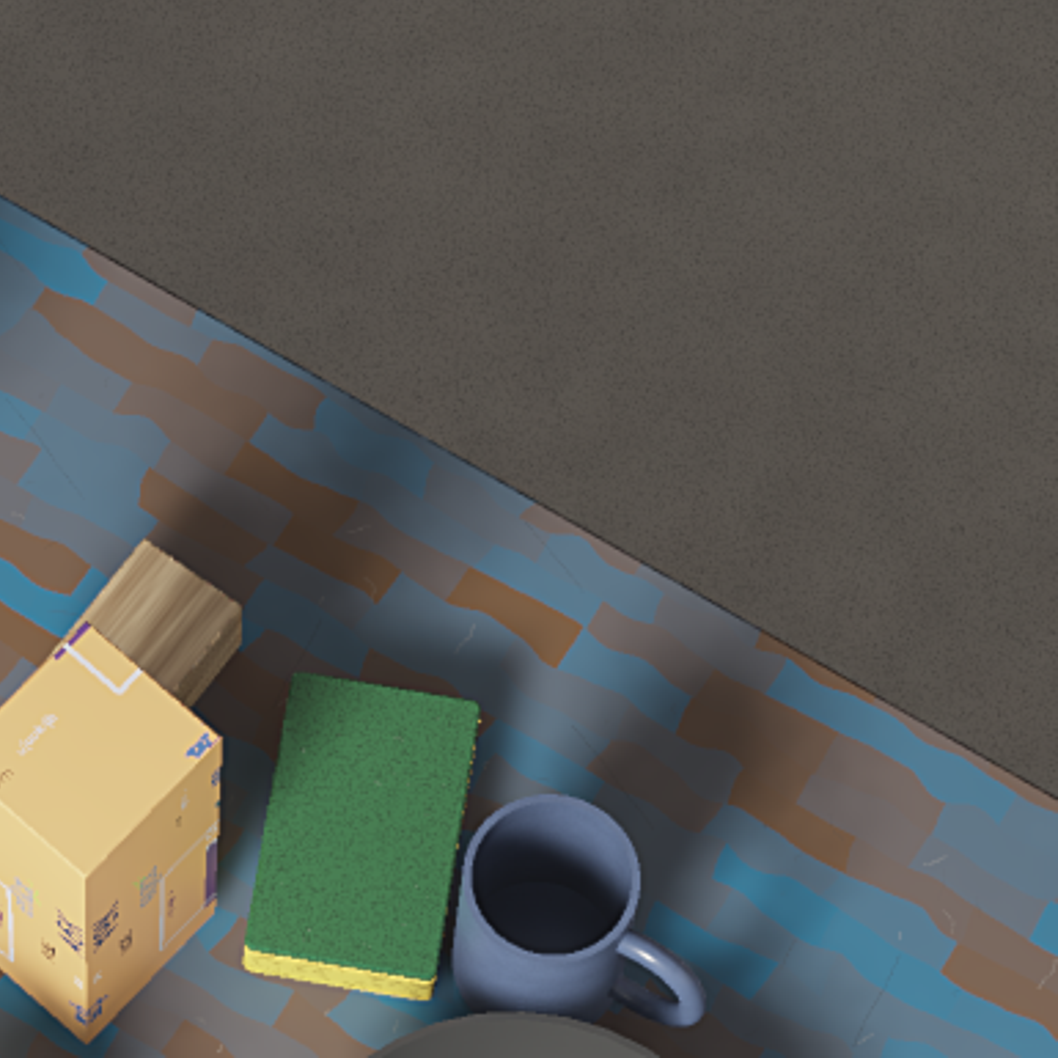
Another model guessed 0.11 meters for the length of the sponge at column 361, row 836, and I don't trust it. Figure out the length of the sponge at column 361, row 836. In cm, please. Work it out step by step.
Depth ~ 290.2 cm
Edge pixels: (335, 985), (386, 685)
Size in pixels = sqrt((386 - 335)**2 + (985 - 685)**2) = 304 px
Focal length ~ 7620 px
Real size = depth * size in pixels / focal length = 290.2 * 304 / 7620 = 11.6 cm
